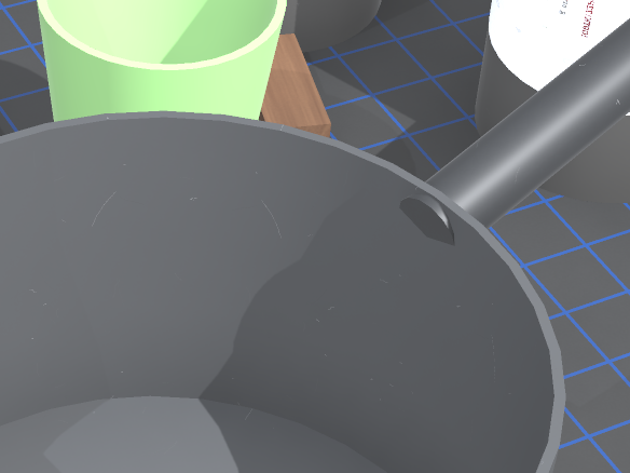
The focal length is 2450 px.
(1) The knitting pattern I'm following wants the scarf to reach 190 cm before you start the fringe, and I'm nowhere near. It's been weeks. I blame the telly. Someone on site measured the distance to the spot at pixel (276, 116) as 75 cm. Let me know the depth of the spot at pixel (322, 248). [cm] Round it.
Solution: 62 cm
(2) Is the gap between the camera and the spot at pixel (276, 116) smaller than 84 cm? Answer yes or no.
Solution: Yes
